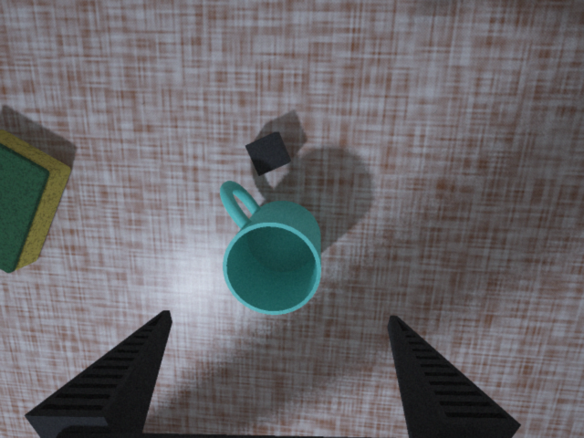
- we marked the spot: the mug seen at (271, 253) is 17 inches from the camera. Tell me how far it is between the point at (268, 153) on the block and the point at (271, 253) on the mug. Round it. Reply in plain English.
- Straight line: 5 inches.
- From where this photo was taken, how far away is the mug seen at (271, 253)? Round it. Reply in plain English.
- It's 17 inches, as stated.
